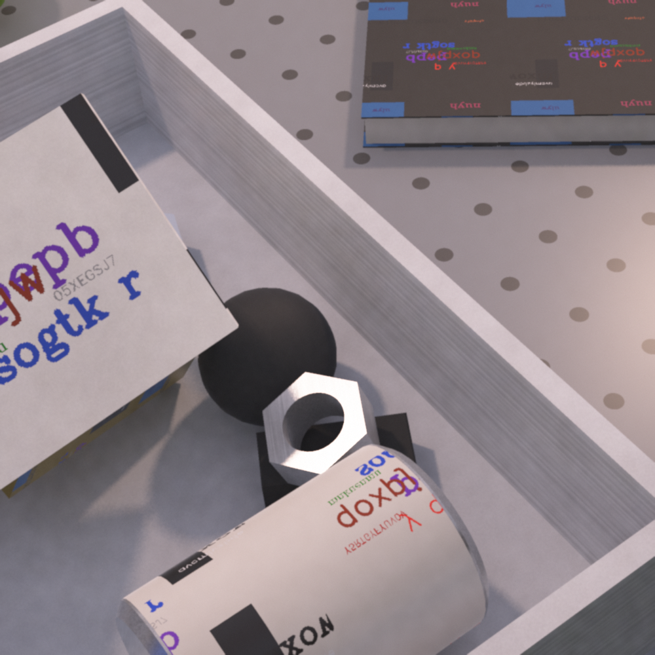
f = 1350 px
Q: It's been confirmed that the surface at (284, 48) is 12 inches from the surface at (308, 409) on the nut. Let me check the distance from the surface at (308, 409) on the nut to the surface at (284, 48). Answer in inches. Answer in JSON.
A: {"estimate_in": 12}
